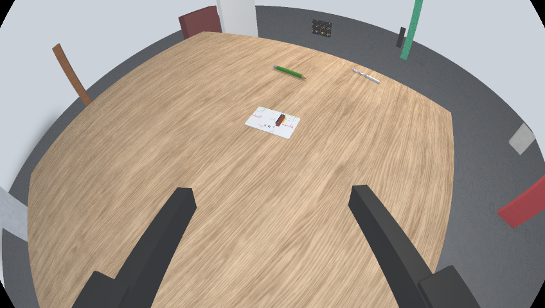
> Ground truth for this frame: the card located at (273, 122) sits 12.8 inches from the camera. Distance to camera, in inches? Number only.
12.8
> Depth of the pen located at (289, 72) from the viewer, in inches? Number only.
16.4
